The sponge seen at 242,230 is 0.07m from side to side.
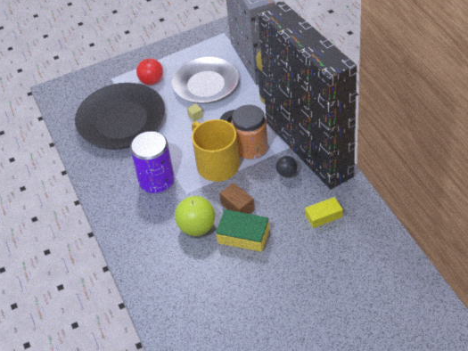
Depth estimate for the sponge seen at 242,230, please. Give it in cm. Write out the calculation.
Actual span ≈ 7.0 cm (your figure)
Opposite edges: (239, 247), (245, 213)
Apparent span = √((245 − 239)² + (247 − 213)²) = 35 px
Focal length ≈ 890 px
Depth = focal length × actual span / apparent span = 890 × 7.0 / 35 = 178.0 cm
